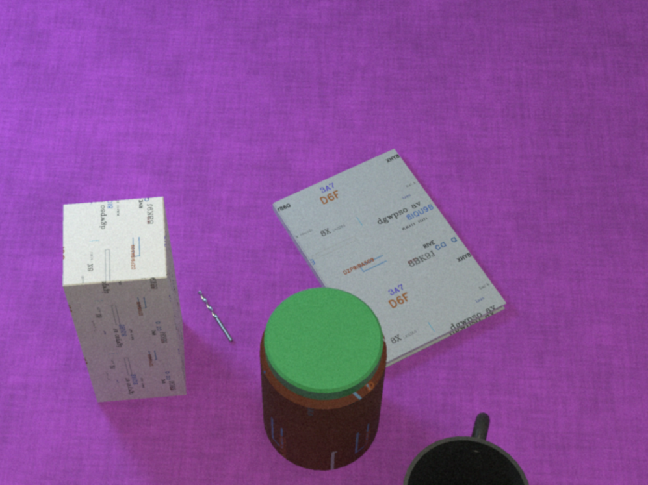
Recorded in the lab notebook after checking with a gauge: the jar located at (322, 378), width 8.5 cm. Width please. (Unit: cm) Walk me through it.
True size ~ 8.5 cm (as stated)
Answer: 8.5 cm
